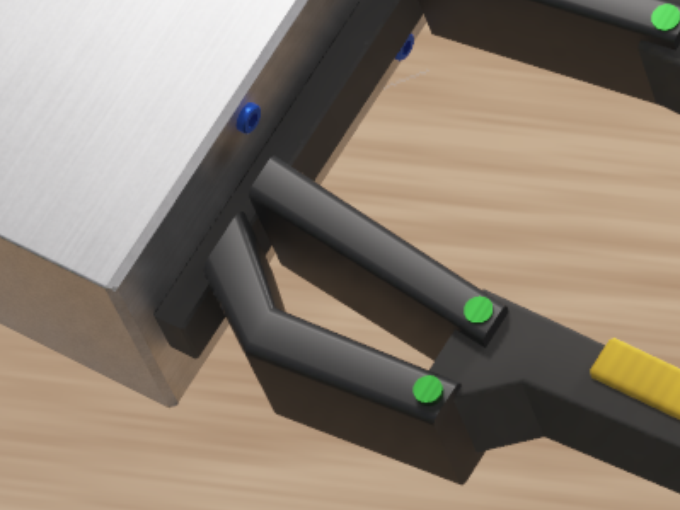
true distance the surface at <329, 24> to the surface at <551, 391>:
0.077 meters
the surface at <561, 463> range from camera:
1.245 meters
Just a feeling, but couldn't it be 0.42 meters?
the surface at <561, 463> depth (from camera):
1.245 meters
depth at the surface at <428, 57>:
1.3 meters
